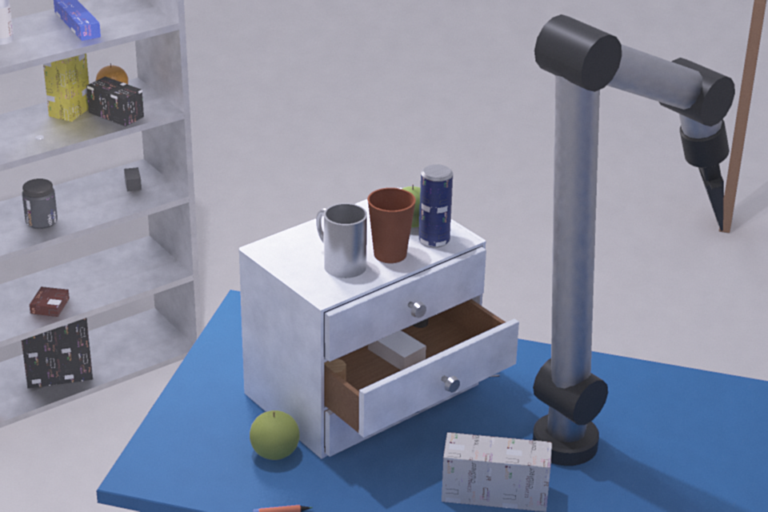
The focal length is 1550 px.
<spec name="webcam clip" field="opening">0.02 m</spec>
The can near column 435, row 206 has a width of 0.05 m.
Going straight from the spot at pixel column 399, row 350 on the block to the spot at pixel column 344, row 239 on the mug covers 0.25 m.
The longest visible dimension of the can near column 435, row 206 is 0.14 m.
